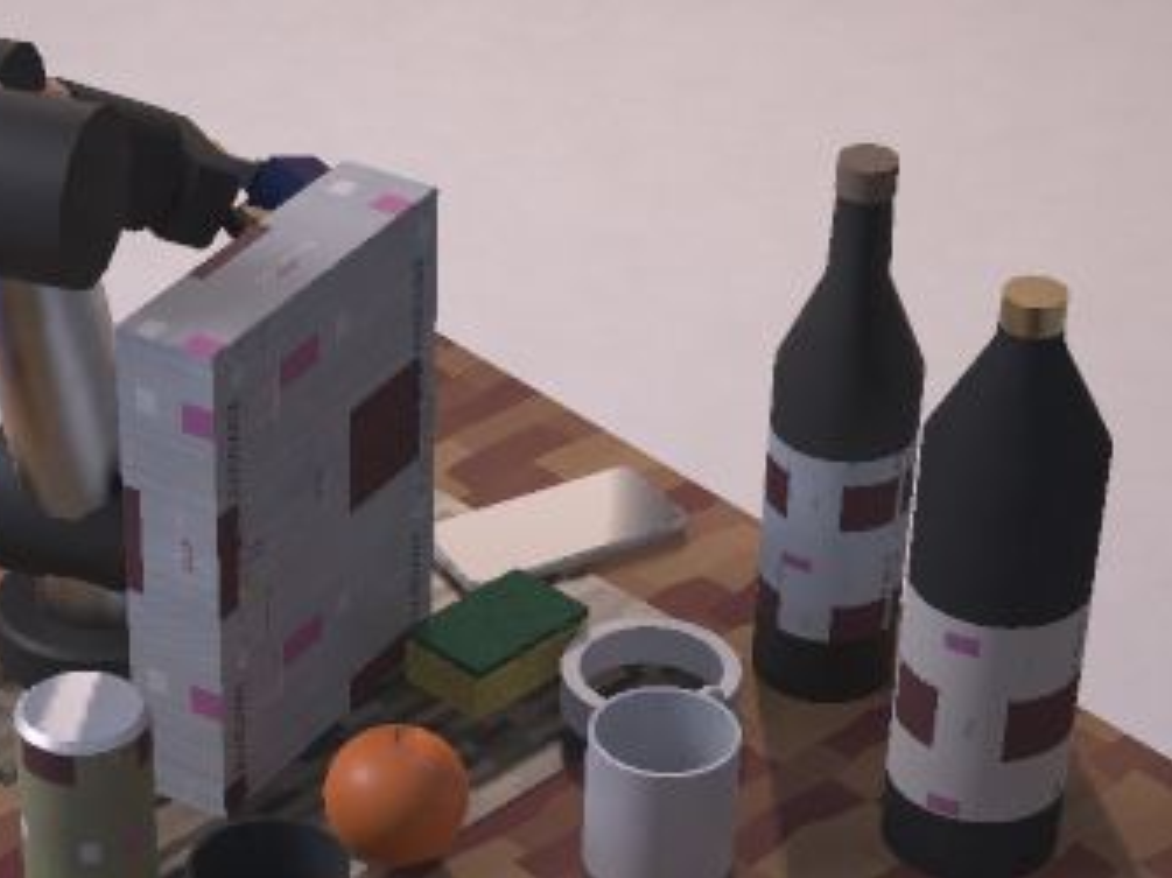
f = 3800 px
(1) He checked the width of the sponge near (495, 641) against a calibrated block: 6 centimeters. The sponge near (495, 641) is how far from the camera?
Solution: 191 centimeters
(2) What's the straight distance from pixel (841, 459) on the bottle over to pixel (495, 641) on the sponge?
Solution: 20 centimeters
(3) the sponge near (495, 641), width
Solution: 6 centimeters
